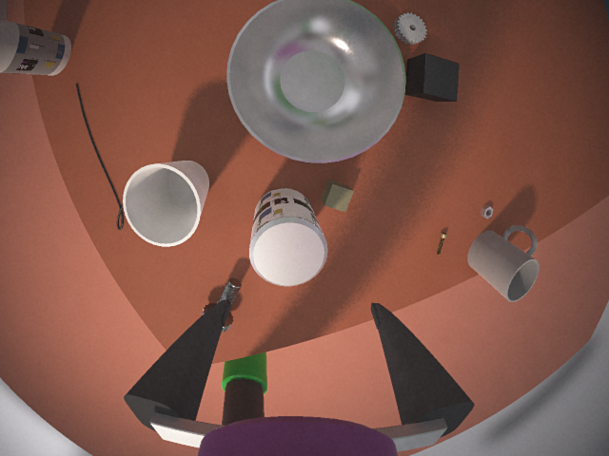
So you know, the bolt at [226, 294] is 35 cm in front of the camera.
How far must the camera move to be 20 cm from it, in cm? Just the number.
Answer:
15
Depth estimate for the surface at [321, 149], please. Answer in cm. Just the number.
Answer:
28.7
